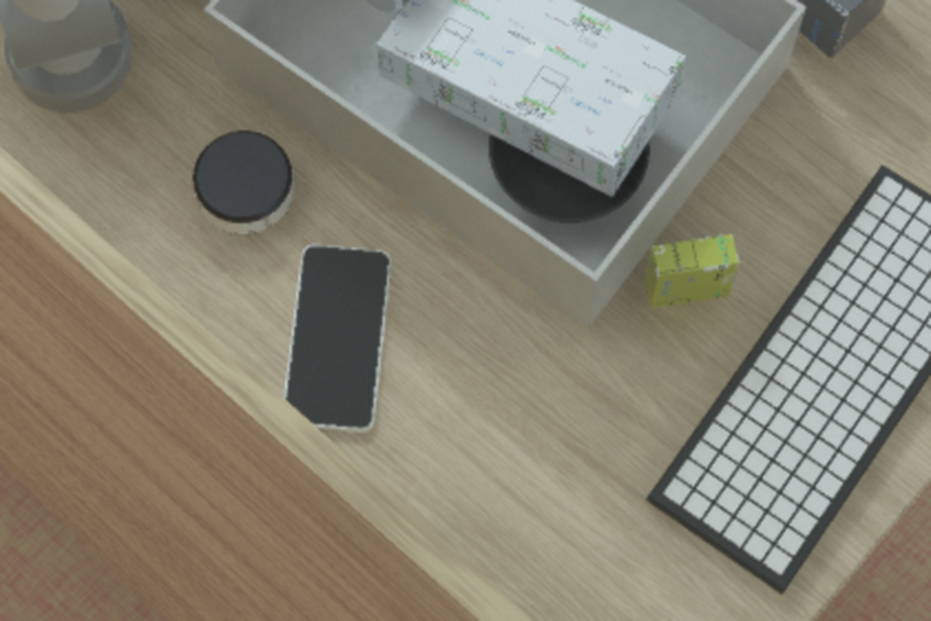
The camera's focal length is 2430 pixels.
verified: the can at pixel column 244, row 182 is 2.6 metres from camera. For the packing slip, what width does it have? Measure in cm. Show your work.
Depth ≈ 260.0 cm (given)
Edge pixels: (193, 182), (293, 182)
Span in pixels = 293 - 193 = 100 px
Real span = depth · span in pixels / focal length = 260.0 · 100 / 2430 = 10.7 cm
